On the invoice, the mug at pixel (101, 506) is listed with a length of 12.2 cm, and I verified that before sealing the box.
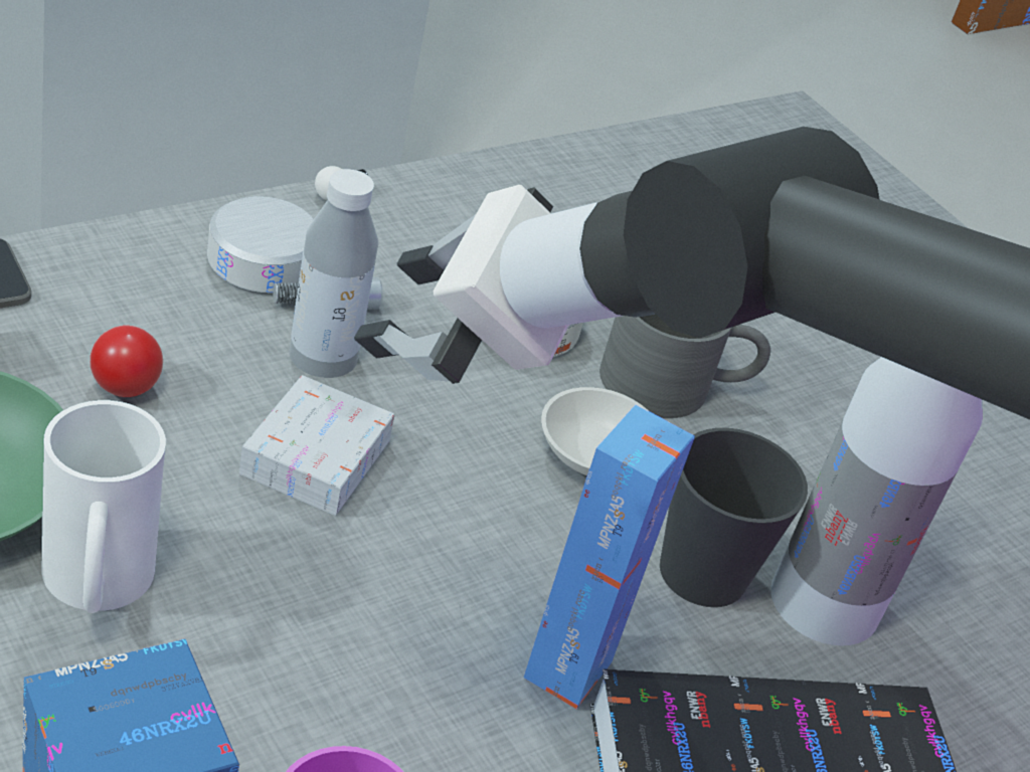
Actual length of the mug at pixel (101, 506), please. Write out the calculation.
Real size = 12.2 cm (your figure)
So the length is 12.2 cm.
